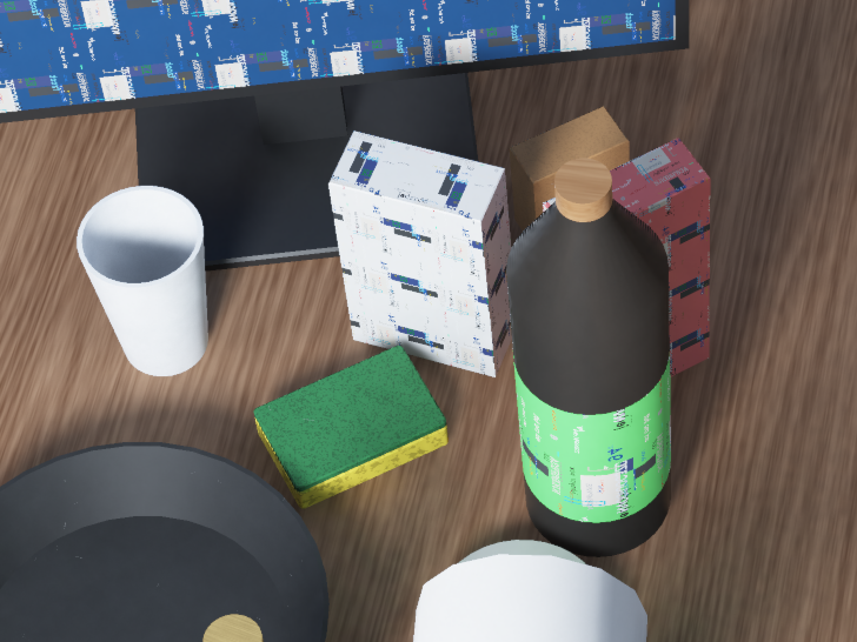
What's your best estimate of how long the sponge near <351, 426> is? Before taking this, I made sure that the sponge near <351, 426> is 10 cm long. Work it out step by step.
Actual size = 10.0 cm (as stated)
There's nothing to calculate: the length is 10.0 cm.
